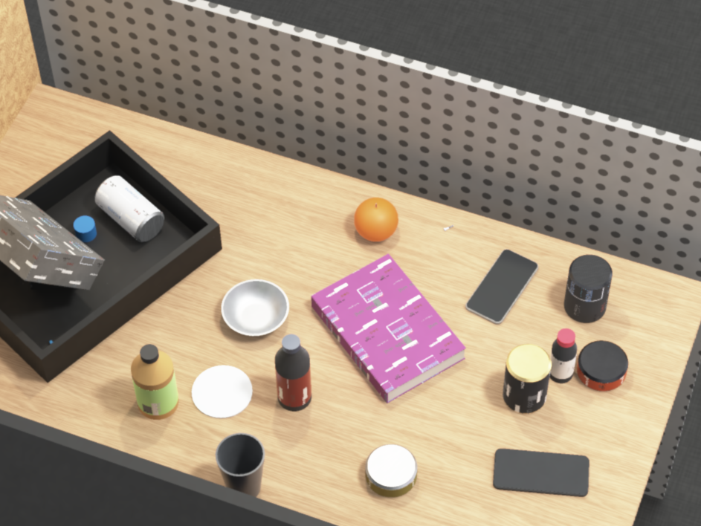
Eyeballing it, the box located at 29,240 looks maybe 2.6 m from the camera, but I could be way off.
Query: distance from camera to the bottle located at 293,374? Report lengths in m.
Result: Around 3 m
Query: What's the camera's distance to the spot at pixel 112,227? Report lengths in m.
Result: Around 3.4 m
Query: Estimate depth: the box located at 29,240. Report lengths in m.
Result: Around 3.1 m
